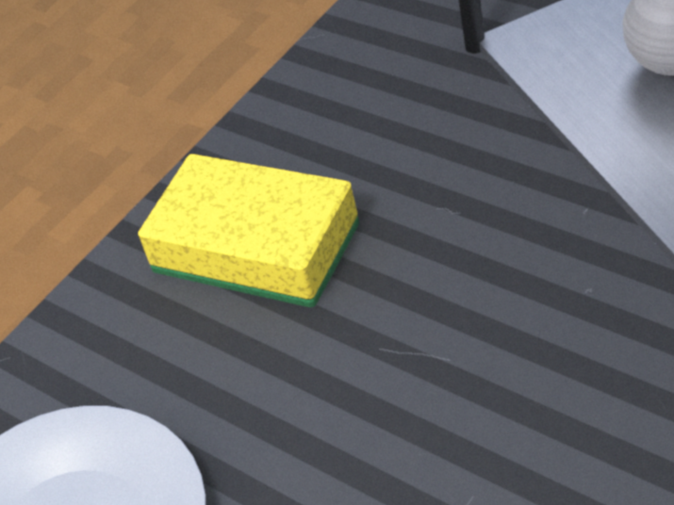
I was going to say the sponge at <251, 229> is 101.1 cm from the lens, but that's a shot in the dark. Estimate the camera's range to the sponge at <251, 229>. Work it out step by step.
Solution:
Physical size ~ 11.1 cm
Edge pixels: (156, 206), (345, 248)
Size in the image = sqrt((345 - 156)**2 + (248 - 206)**2) = 194 px
Focal length ~ 1450 px
Depth = focal length * physical size / size in the image = 1450 * 11.1 / 194 = 83.0 cm
